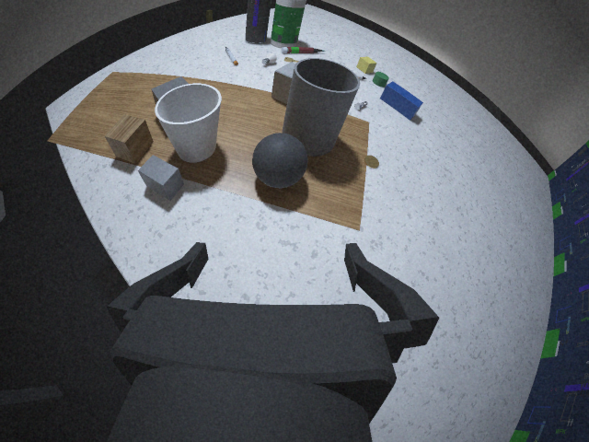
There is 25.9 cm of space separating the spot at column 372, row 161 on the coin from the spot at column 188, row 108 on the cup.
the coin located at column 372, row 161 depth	33.3 cm
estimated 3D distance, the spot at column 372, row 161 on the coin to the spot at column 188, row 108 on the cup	25.9 cm
